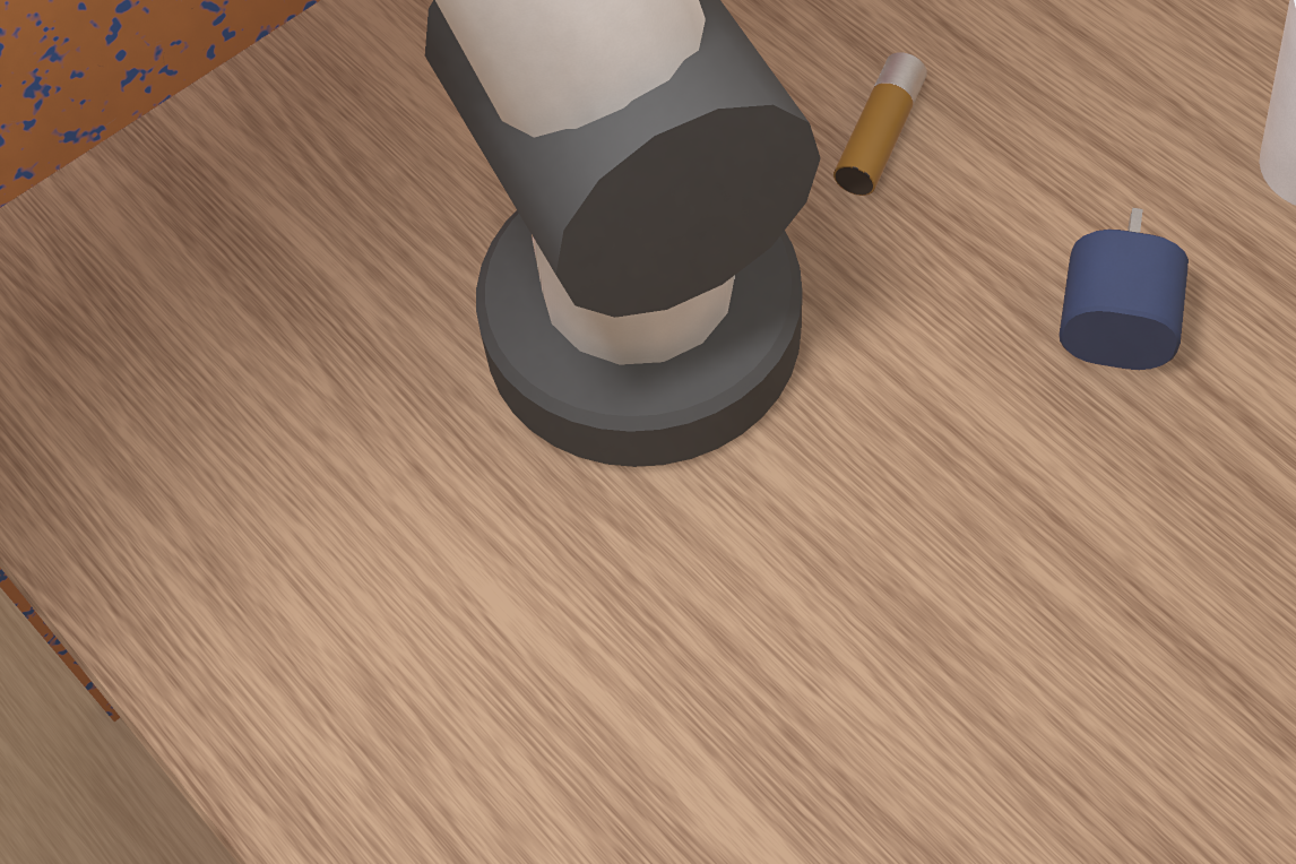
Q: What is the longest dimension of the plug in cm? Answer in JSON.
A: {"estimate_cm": 6.3}
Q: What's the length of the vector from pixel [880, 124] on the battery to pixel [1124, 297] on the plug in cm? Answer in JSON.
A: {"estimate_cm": 13.4}
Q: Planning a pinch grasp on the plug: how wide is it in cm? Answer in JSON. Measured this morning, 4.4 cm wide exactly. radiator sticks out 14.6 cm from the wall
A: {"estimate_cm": 4.4}
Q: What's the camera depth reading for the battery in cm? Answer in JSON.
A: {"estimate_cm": 76.5}
